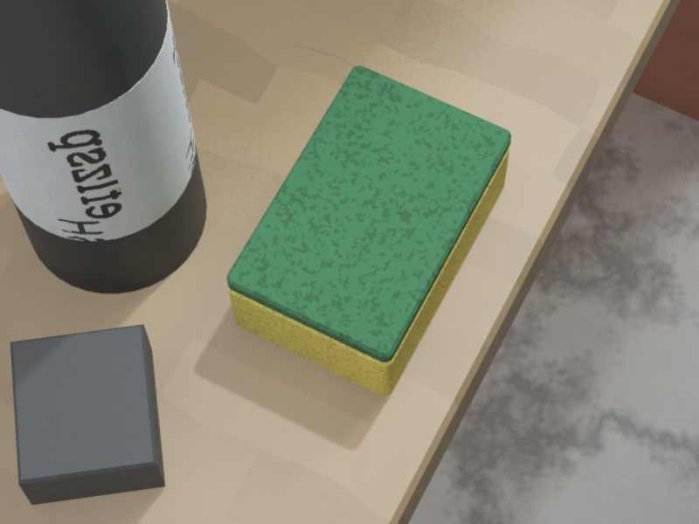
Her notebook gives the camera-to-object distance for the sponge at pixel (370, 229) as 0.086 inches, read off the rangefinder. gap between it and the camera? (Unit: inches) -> It looks closer to 20.6 inches, so I'd double-check that 0.086 inches.
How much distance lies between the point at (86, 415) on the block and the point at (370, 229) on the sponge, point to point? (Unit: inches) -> 4 inches
